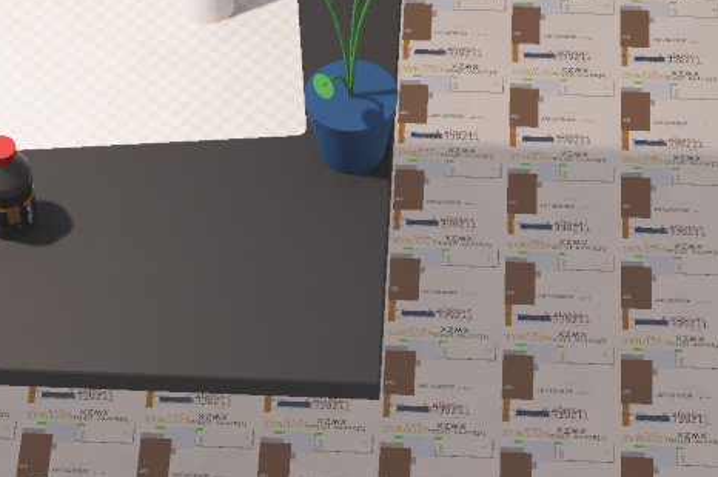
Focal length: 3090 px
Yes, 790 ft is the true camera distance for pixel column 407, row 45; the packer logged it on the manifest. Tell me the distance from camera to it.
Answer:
About 14 ft, going by the photo. Is 790 ft a typo?
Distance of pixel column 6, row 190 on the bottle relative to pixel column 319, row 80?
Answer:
about 1 ft
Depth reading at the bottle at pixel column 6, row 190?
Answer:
about 10 ft
